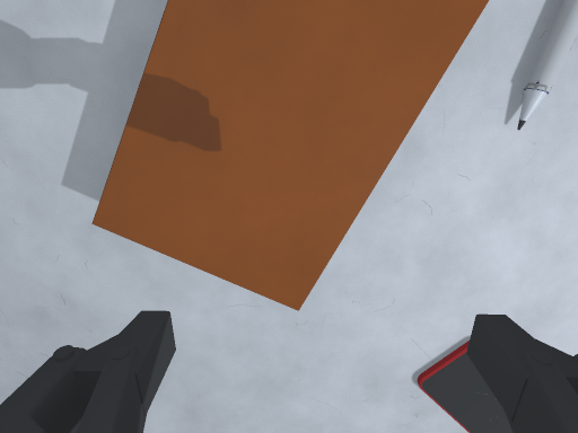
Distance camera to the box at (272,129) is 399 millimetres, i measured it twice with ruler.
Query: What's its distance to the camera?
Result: 399 millimetres.
